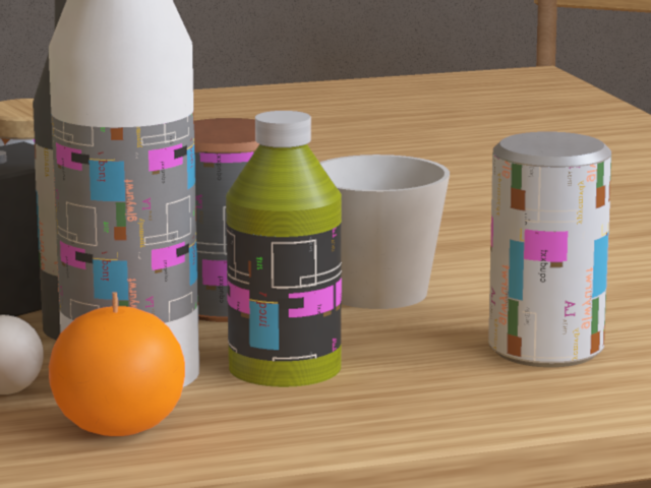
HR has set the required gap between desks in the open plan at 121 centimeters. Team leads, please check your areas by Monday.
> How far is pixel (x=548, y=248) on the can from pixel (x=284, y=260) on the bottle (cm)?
14.7
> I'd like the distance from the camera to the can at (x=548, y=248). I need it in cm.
113.4
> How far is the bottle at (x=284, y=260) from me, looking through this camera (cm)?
110.9
